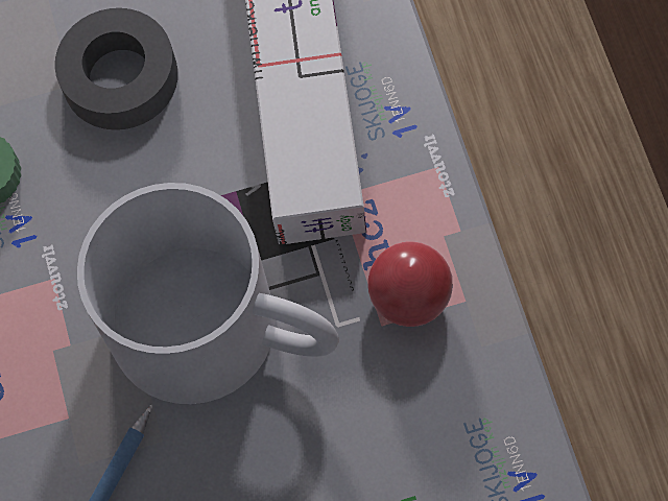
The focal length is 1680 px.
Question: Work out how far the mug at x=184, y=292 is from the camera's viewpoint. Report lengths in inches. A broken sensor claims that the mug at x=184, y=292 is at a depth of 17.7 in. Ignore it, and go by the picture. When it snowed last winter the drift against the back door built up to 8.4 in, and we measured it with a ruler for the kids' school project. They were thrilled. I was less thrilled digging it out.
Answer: 31.8 in

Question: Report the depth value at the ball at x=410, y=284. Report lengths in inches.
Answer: 30.1 in

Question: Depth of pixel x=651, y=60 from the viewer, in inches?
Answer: 65.9 in

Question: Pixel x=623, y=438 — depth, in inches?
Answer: 66.5 in

